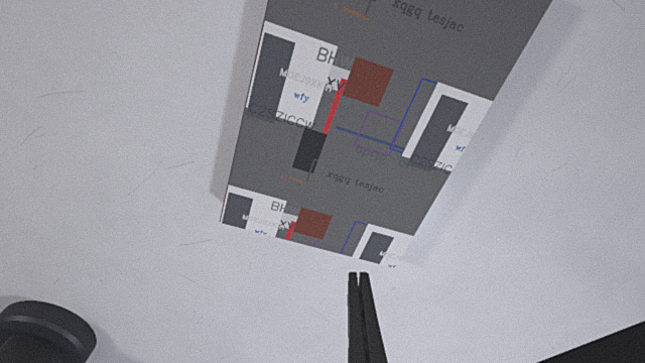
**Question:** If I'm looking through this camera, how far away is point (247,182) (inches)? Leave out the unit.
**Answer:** 9

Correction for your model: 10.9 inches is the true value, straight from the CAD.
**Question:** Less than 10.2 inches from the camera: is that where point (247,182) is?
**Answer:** No

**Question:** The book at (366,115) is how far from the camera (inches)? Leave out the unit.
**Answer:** 9.8

